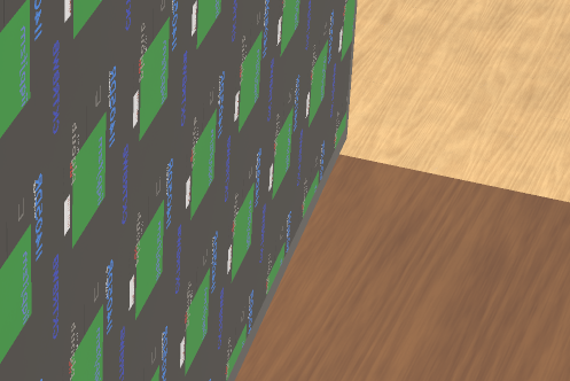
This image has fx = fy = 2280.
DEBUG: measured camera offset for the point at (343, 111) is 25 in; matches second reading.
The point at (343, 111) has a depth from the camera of 25 in.
